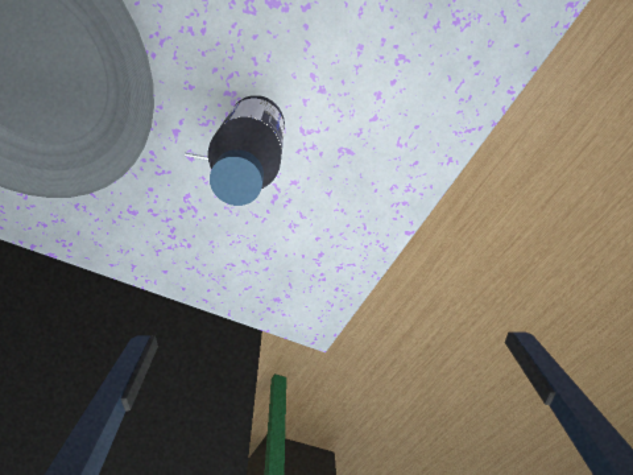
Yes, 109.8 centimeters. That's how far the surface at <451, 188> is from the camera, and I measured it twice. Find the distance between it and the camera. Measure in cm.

109.8 cm.

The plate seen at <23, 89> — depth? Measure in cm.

~25.1 cm.

